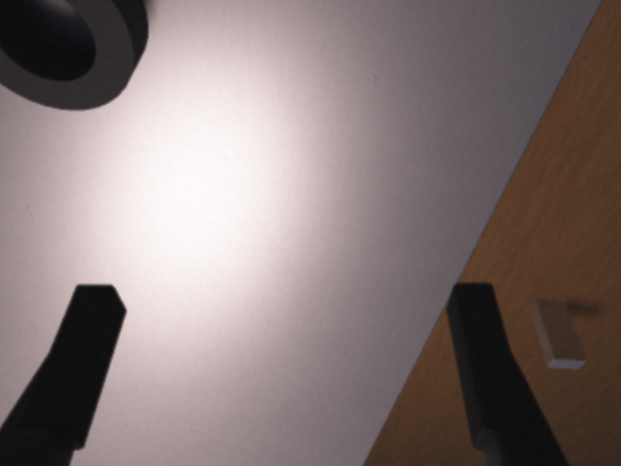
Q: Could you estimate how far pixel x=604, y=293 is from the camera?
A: About 185.2 centimeters
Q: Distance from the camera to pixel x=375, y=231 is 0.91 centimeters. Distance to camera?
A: It looks closer to 25.1 centimeters, so I'd double-check that 0.91 centimeters.
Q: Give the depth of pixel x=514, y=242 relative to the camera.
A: About 165.8 centimeters
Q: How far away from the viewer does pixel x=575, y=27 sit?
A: About 16.9 centimeters
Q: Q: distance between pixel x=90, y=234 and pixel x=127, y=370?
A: About 15.2 centimeters
